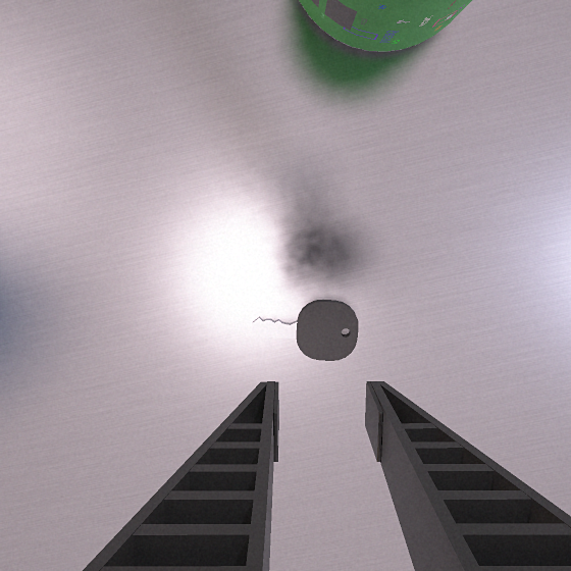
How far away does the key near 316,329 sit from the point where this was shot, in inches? 7.9
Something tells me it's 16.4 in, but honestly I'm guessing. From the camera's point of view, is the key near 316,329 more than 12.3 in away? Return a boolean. False
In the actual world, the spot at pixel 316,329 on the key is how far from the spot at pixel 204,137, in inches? 3.7
